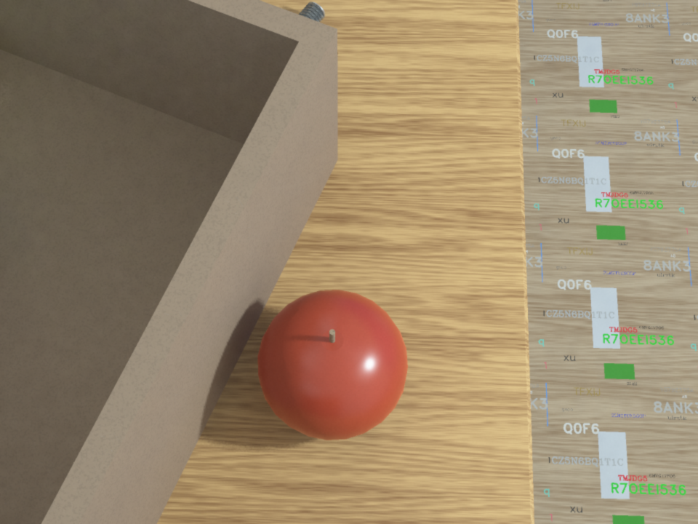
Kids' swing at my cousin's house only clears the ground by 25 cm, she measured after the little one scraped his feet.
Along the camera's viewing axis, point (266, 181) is 55.4 cm out.
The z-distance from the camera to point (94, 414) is 61.9 cm.
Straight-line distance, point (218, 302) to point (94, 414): 10.8 cm.
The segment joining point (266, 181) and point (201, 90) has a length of 11.3 cm.
